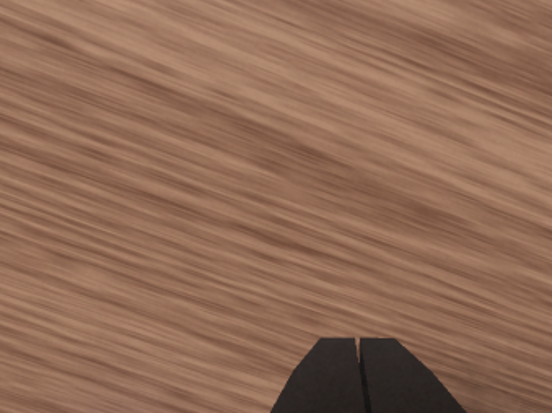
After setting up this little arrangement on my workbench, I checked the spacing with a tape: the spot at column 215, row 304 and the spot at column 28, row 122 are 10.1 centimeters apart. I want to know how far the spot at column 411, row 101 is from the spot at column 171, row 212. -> 10.2 centimeters
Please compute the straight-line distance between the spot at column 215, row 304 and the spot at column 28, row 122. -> 10.1 centimeters
